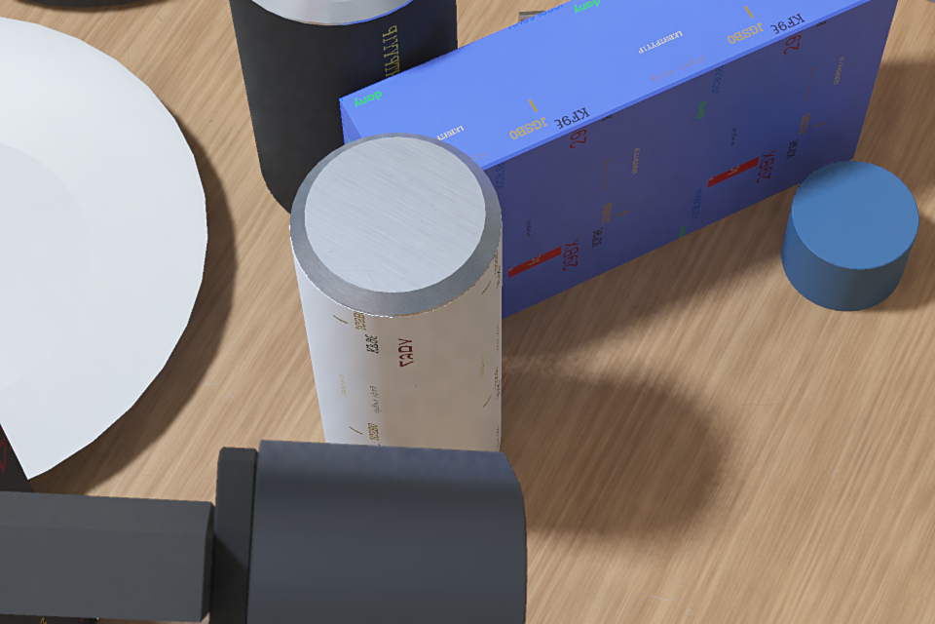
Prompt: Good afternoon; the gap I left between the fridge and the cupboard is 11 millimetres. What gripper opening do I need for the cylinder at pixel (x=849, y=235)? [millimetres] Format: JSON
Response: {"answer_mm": 38}

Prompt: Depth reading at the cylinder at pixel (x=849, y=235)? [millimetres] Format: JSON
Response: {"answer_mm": 629}

